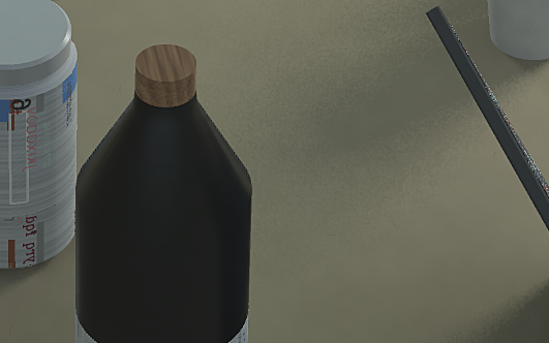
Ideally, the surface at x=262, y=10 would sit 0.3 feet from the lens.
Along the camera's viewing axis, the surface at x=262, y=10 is 10.3 feet out.
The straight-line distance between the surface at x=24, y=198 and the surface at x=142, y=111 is 1.1 feet.
